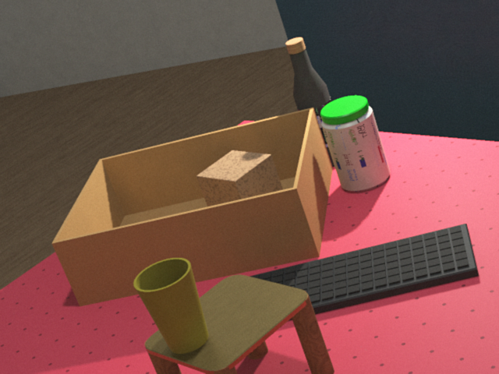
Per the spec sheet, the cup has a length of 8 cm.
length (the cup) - 8 cm.
